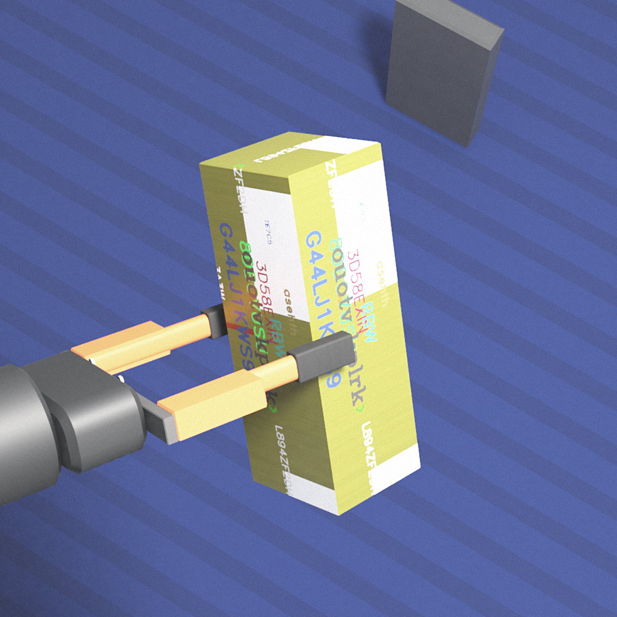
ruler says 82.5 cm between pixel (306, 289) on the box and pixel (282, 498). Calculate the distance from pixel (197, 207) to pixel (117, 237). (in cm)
Straight line: 9.2 cm.

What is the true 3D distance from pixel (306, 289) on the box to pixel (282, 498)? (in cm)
82.5 cm

